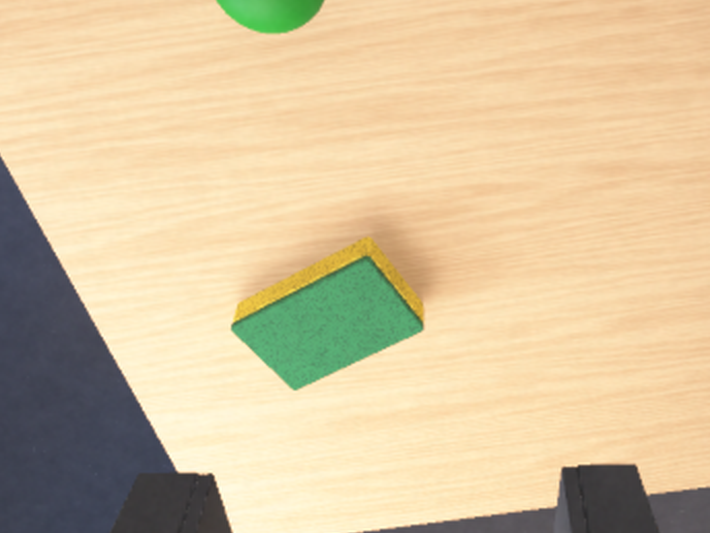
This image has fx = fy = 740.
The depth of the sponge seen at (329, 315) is 483mm.
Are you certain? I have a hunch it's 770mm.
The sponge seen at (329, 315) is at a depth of 483mm.
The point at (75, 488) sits 1926mm from the camera.
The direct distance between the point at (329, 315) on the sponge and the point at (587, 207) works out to 180mm.
